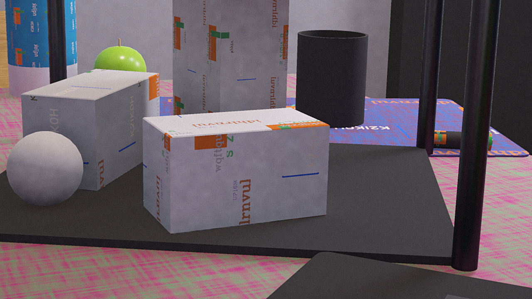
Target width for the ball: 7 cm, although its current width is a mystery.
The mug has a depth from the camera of 97 cm.
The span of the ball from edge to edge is 6 cm.
